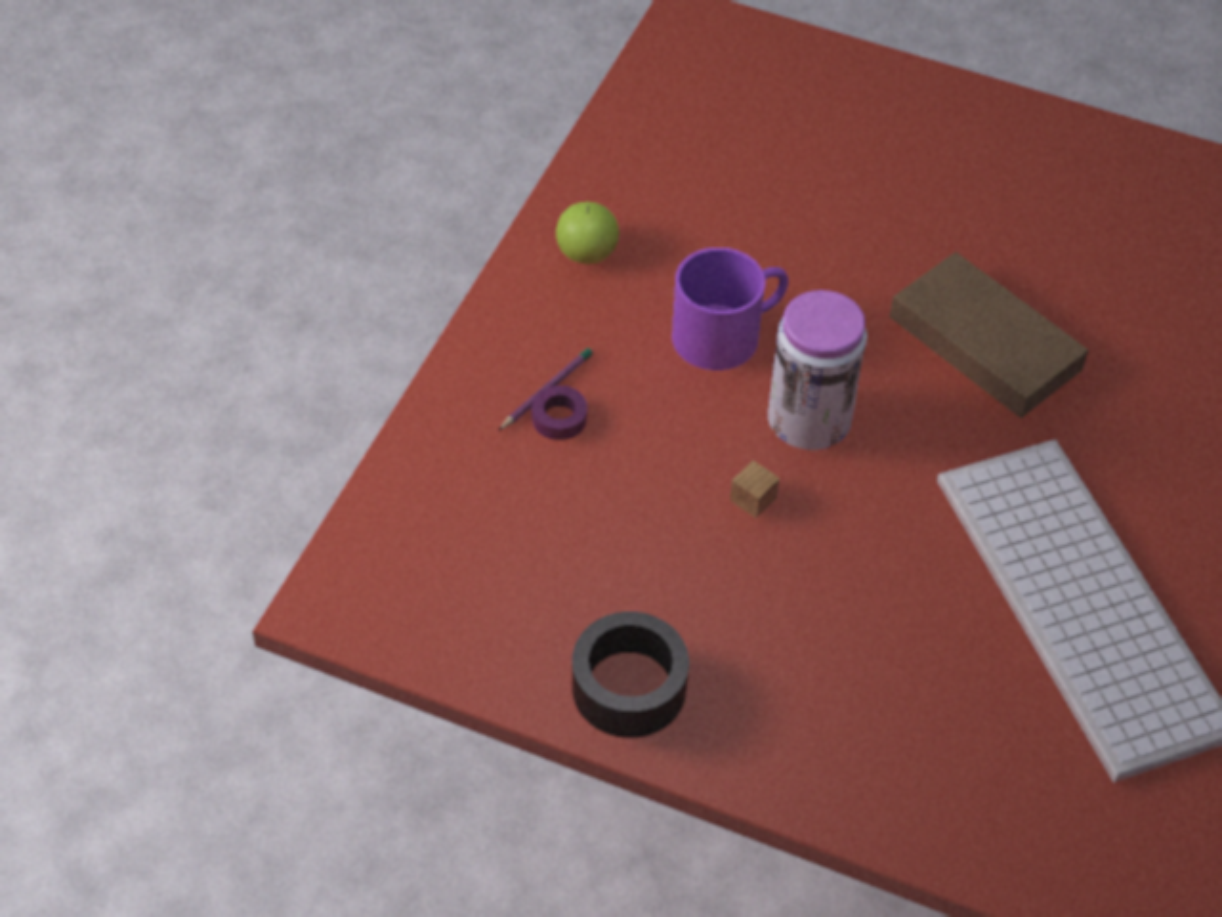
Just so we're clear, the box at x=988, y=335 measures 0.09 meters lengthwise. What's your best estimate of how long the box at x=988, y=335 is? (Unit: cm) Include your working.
Physical span = 9.0 cm (as stated)
There's nothing to calculate: the length is 9.0 cm.
